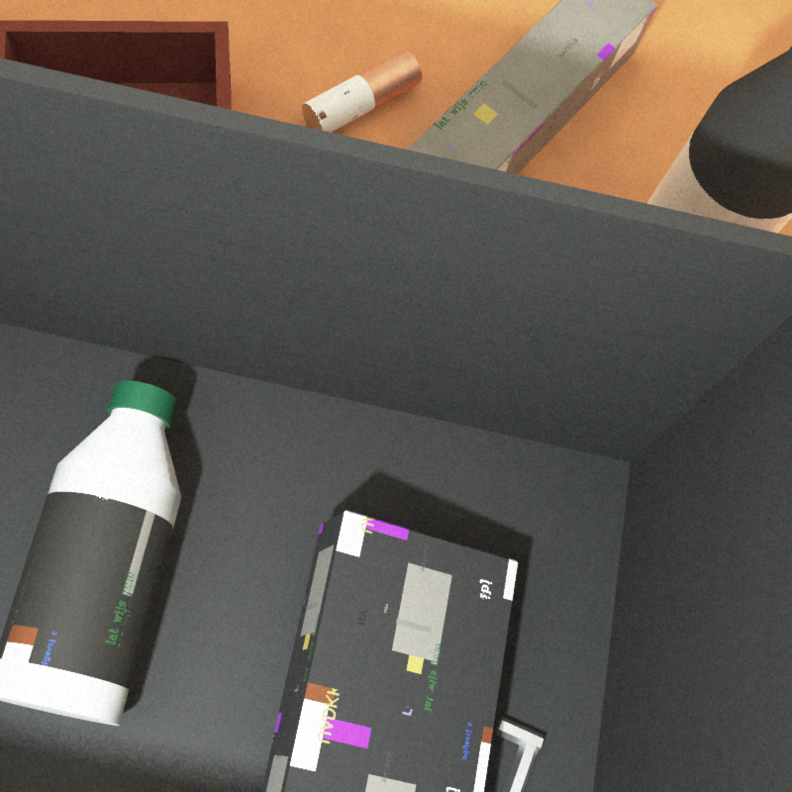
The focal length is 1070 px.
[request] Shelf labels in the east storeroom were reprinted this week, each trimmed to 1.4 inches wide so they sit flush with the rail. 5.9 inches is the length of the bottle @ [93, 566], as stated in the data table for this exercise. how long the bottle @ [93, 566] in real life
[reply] 5.9 inches.
